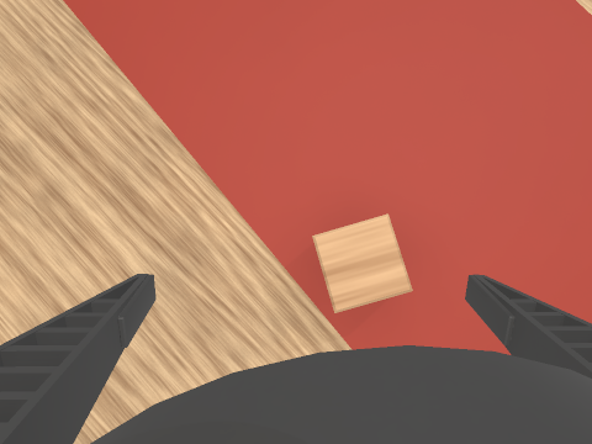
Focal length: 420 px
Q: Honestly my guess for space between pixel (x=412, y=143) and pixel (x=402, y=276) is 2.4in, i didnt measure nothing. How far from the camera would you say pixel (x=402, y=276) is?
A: 7.4in.
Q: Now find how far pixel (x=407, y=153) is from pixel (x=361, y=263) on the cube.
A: 3.1in.
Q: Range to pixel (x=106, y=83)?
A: 10in.
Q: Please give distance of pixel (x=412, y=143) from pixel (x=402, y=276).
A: 3.3in.
